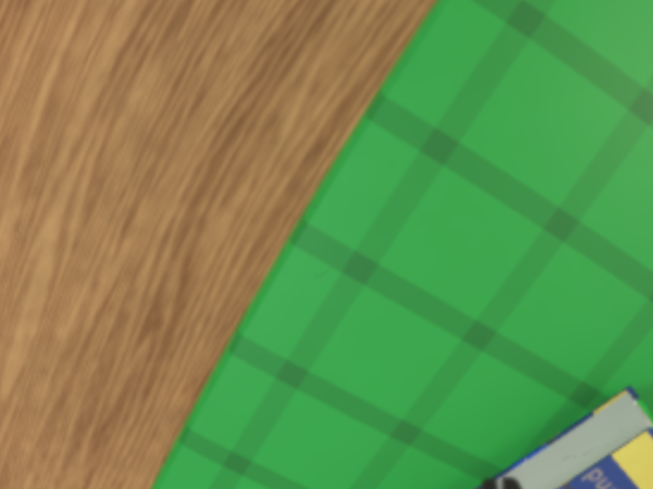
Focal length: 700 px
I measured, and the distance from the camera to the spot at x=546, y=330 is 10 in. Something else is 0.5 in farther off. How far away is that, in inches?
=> Going by the figure you gave, it's 10.5 in.
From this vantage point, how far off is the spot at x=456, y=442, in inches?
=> It's 10.8 in away.
